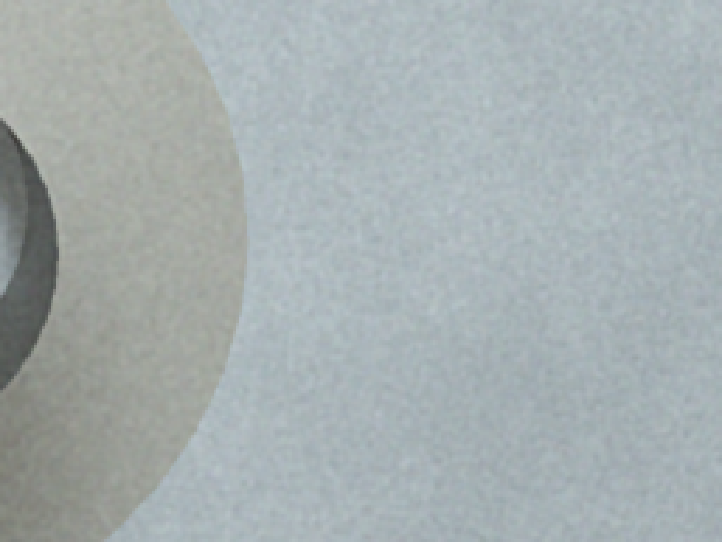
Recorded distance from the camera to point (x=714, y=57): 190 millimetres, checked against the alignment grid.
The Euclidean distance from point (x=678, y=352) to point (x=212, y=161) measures 85 millimetres.
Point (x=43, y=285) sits 146 millimetres from the camera.
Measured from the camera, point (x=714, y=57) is 190 millimetres away.
